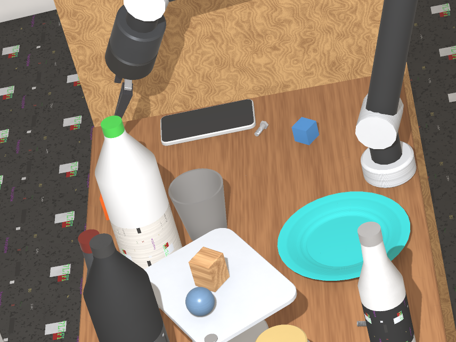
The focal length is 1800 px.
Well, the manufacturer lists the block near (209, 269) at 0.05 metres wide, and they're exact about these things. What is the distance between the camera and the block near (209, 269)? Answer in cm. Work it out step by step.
True size ≈ 5.0 cm, as given
Endpoints: (192, 274), (226, 264)
Size in the image = √((226 - 192)² + (274 - 264)²) = 35 px
Distance from the camera = focal length × true size / size in the image = 1800 × 5.0 / 35 = 257.1 cm
